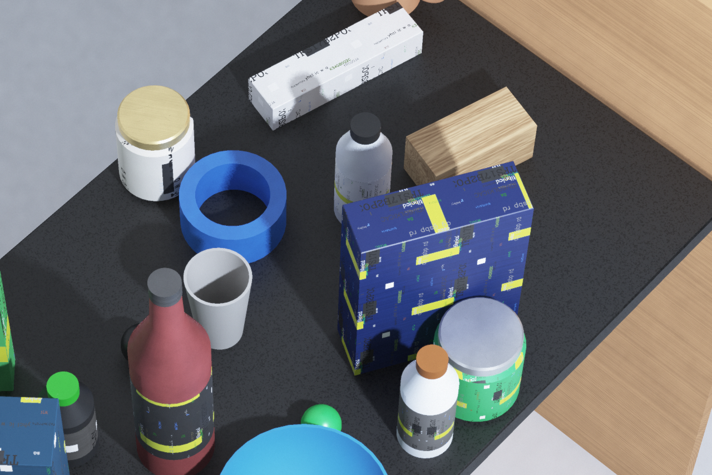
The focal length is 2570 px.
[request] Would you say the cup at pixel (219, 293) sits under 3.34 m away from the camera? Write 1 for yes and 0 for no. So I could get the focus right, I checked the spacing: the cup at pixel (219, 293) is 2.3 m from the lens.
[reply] 1
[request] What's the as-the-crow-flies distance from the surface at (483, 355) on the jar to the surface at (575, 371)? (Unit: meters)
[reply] 0.79 m
